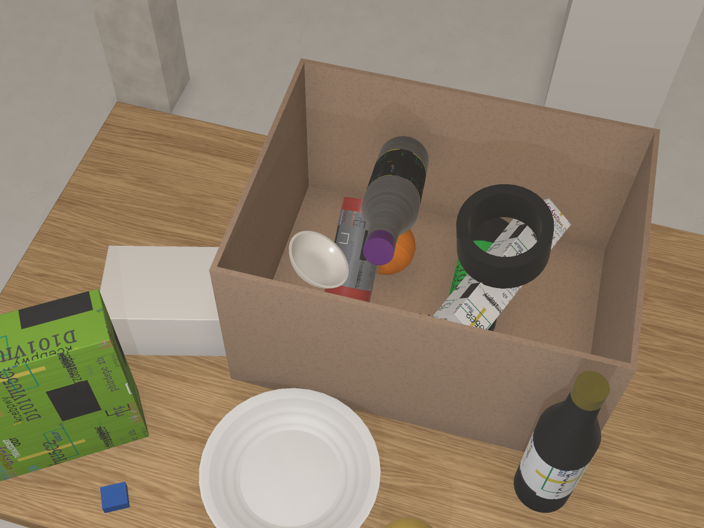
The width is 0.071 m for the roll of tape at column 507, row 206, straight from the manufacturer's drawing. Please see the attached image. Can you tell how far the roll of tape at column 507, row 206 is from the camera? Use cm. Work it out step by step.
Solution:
Real span = 7.1 cm, as given
Opposite edges: (456, 236), (552, 236)
Apparent span = 552 - 456 = 96 px
Focal length ≈ 910 px
Distance = focal length · real span / apparent span = 910 · 7.1 / 96 = 67.3 cm
